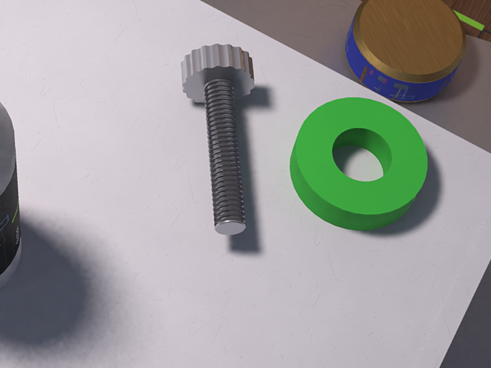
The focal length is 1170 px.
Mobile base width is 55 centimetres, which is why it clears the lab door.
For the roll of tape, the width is 6.9 centimetres.
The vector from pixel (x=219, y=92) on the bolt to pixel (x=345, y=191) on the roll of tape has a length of 8.3 centimetres.
